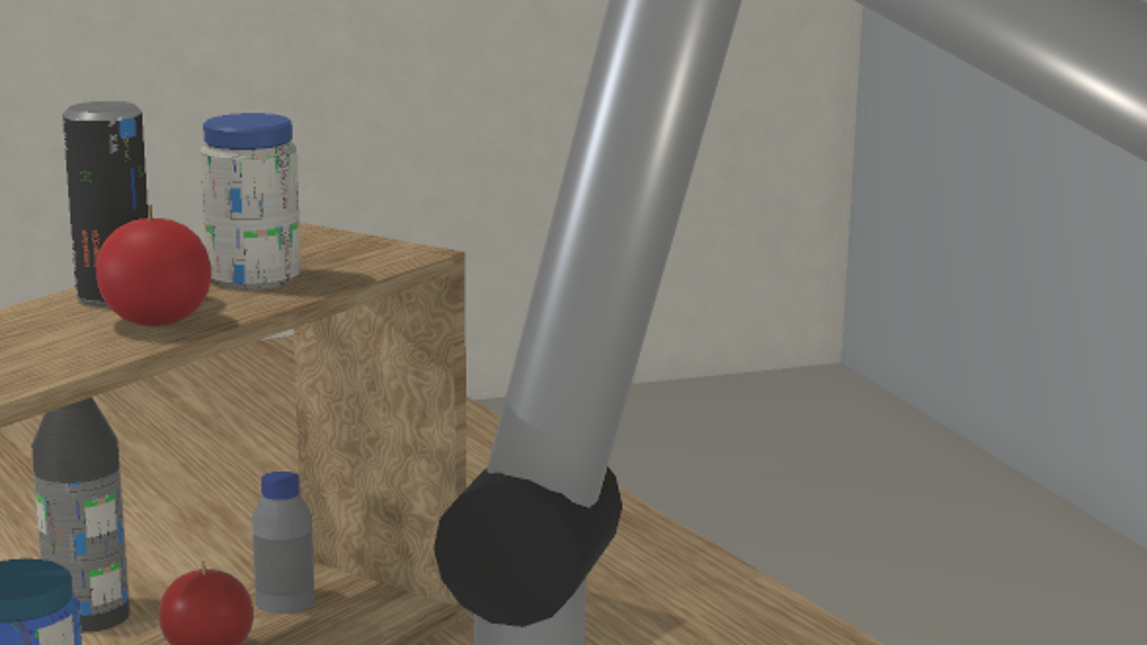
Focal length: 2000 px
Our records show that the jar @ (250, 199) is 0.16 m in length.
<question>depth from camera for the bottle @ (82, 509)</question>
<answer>2.05 m</answer>
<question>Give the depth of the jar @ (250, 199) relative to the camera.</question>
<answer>1.83 m</answer>
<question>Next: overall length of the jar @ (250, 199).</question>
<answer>0.16 m</answer>
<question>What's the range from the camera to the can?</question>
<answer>1.77 m</answer>
